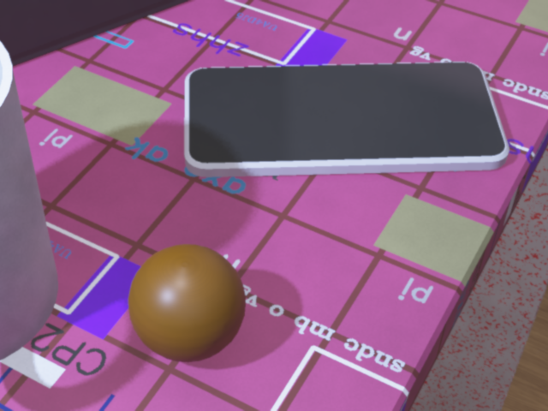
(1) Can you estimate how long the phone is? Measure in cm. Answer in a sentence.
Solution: The overall length of the phone works out to 14.3cm.
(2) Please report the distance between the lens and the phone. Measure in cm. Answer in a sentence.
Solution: The camera sees the phone at a depth of 43.9cm.
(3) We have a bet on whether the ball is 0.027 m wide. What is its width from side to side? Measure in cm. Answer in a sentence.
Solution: In reality, the ball is 4.1cm wide.
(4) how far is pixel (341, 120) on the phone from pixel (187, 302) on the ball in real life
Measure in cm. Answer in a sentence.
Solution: Pixel (187, 302) on the ball and pixel (341, 120) on the phone are 14.6cm apart.
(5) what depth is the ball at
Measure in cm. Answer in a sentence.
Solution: Along the camera's viewing axis, the ball is 33.1cm out.
